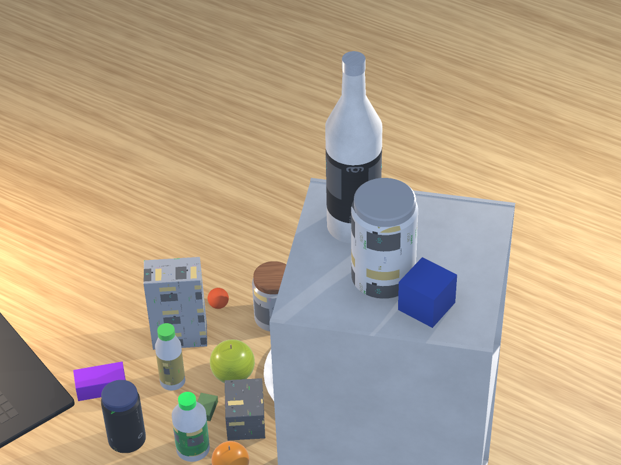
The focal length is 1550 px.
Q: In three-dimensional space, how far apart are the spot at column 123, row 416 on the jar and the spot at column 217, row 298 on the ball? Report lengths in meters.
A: 0.37 meters
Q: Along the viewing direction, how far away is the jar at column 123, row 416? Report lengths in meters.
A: 2.6 meters
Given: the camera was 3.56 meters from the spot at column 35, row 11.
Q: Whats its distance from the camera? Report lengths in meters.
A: 3.56 meters
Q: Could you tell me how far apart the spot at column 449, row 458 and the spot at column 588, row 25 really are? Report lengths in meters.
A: 1.57 meters
